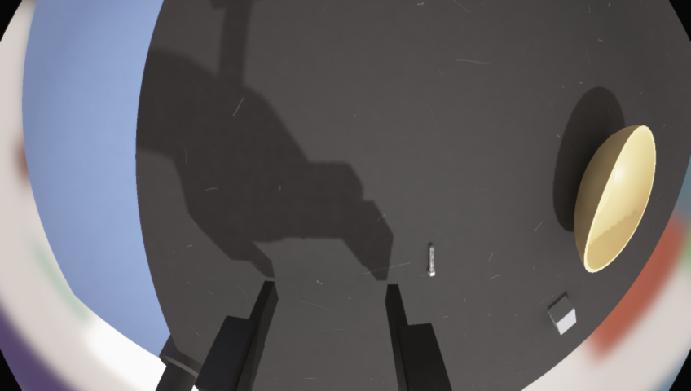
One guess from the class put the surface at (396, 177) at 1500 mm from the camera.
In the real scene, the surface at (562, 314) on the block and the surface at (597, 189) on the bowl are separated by 195 mm, point to point.
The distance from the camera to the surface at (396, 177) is 123 mm.
